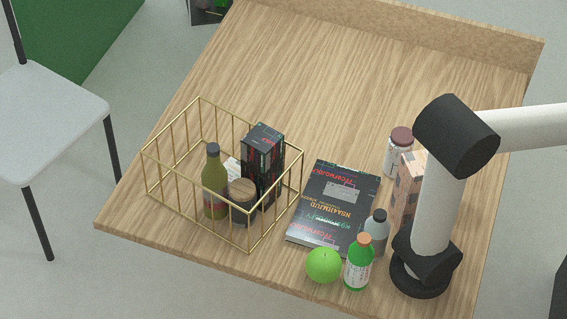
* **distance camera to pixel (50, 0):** 292 centimetres
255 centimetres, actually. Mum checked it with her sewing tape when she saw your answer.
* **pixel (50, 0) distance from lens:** 255 centimetres
